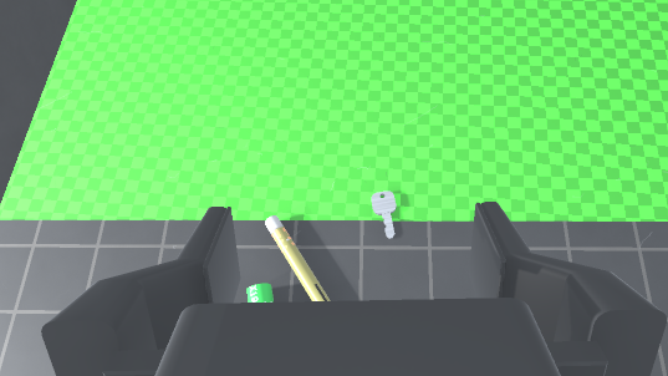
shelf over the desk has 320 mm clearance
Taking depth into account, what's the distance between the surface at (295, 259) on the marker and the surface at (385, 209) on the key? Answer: 81 mm.
